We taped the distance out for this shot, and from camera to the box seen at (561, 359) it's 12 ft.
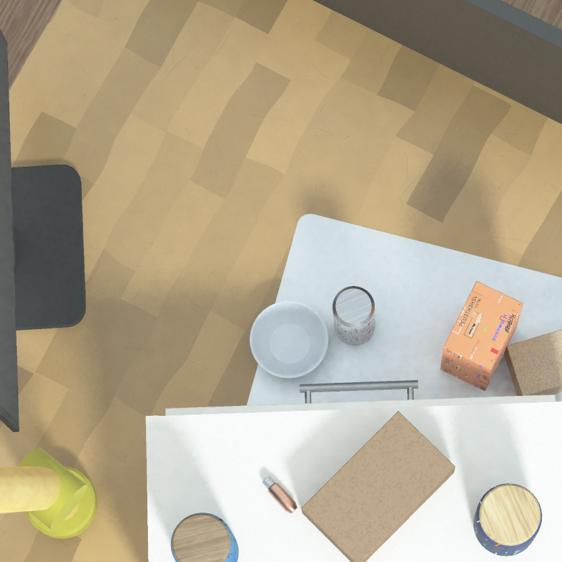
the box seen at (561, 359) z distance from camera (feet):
12
